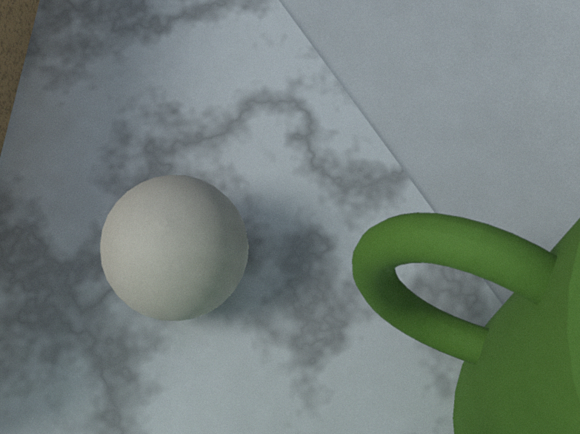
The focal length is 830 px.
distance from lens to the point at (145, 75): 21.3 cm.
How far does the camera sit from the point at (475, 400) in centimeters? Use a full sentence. The camera sees the point at (475, 400) at a depth of 15.7 cm.
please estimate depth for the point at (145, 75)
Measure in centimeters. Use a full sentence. The depth of the point at (145, 75) is 21.3 cm.
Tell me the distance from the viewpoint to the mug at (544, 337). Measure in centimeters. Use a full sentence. The mug at (544, 337) is at a depth of 11.2 cm.
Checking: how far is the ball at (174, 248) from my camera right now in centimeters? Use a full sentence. The depth of the ball at (174, 248) is 16.4 cm.
